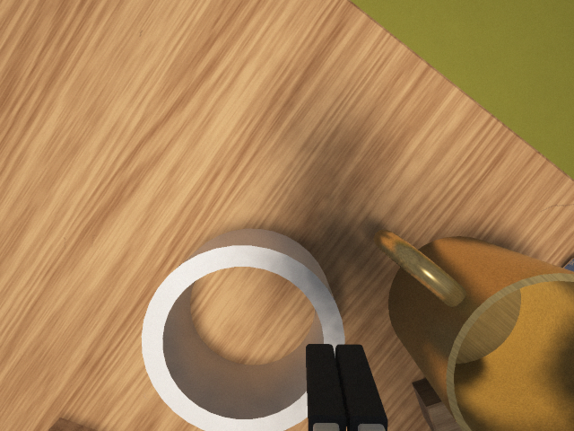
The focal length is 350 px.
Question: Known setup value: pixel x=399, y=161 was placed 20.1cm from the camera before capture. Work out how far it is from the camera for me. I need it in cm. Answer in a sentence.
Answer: Seen from the camera, pixel x=399, y=161 lies at a depth of 20.1cm.

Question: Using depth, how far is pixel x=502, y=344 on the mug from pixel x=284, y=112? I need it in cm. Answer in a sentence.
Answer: The straight-line distance between pixel x=502, y=344 on the mug and pixel x=284, y=112 is 19cm.

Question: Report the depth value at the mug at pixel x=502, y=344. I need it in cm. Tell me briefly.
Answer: The depth at the mug at pixel x=502, y=344 is 21cm.

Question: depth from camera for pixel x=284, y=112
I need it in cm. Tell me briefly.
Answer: The range from the camera to pixel x=284, y=112 is 19.7cm.

